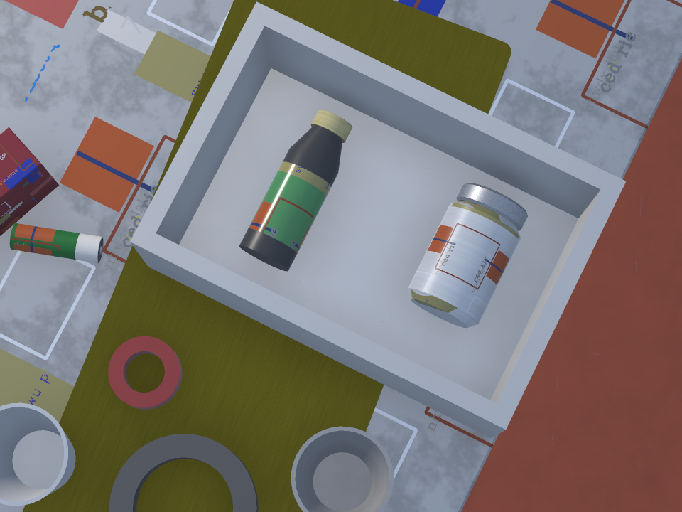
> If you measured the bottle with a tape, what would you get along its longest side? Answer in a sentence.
It comes to about 0.13 metres.
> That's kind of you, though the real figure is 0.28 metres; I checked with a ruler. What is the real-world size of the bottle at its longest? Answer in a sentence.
I'll go with the given 0.28 metres.
